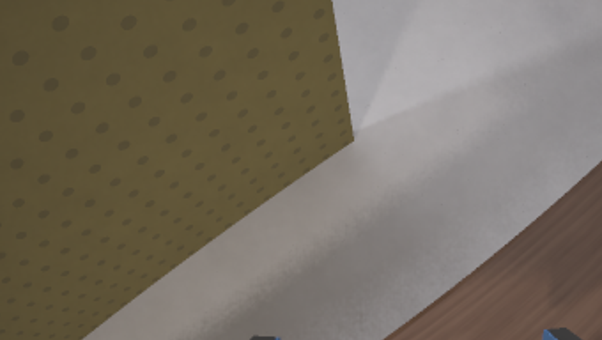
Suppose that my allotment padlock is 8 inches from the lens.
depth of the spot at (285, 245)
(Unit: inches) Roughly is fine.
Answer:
Roughly 33 inches from the viewpoint.
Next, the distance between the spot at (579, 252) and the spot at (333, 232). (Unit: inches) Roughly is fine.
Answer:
Just about 26 inches.
